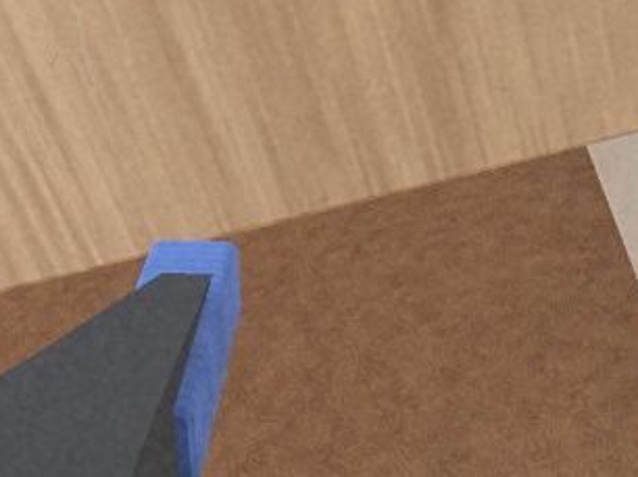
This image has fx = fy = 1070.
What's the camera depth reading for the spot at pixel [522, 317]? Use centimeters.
roughly 65.7 centimeters
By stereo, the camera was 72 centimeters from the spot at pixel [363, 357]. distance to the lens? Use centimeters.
72 centimeters
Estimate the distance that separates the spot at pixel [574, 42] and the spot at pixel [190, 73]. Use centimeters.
roughly 8.9 centimeters
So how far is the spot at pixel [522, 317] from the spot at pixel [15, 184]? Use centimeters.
roughly 48.5 centimeters
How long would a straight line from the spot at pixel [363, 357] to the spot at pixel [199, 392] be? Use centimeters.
roughly 62.1 centimeters
